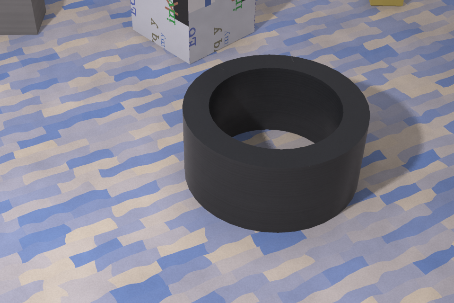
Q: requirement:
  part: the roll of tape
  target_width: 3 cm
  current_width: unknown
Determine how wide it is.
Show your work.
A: Depth ~ 38.1 cm
Edges: (183, 143), (365, 143)
Size in the image = 365 - 183 = 182 px
Focal length ~ 690 px
True size = depth * size in the image / focal length = 38.1 * 182 / 690 = 10.0 cm
